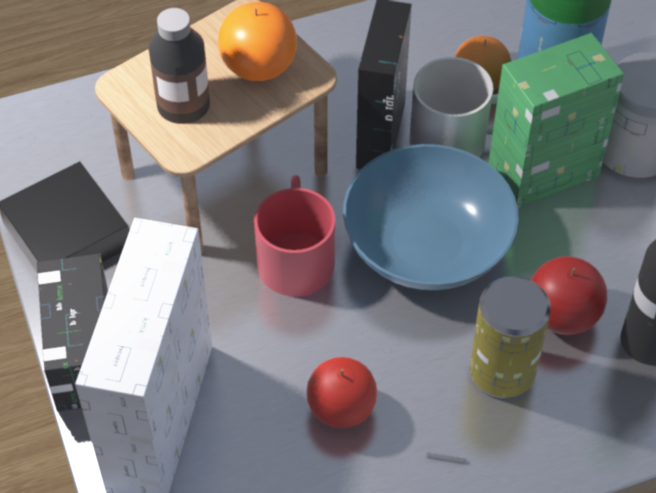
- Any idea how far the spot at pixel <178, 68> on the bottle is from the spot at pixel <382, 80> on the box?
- about 0.7ft
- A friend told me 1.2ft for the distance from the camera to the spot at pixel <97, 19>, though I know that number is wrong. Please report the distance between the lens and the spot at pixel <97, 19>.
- about 9ft
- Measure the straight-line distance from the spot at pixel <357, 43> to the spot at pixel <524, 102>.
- about 1ft
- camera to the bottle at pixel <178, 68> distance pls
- about 4.5ft
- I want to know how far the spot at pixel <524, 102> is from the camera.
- about 4.7ft
